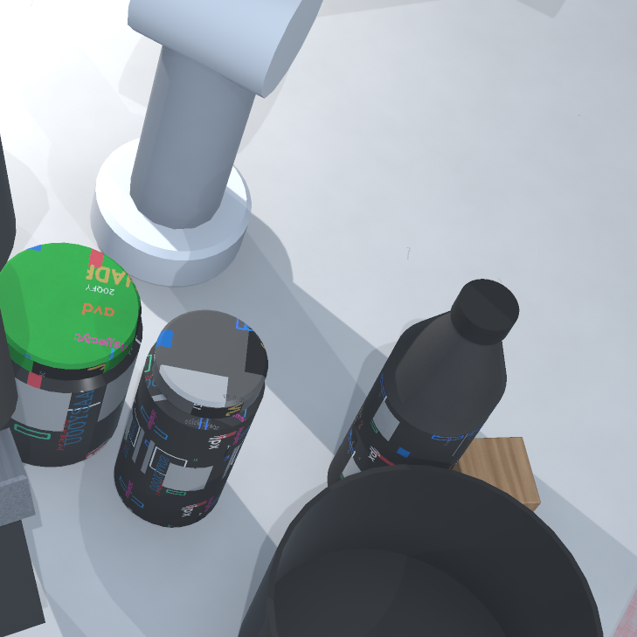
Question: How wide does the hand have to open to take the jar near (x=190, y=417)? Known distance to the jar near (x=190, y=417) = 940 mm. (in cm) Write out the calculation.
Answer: Depth ≈ 94.0 cm (from the question)
Edge pixels: (135, 395), (243, 442)
Span in pixels = √((243 - 135)² + (442 - 395)²) = 118 px
Focal length ≈ 1530 px
Real span = depth × span in pixels / focal length = 94.0 × 118 / 1530 = 7.2 cm
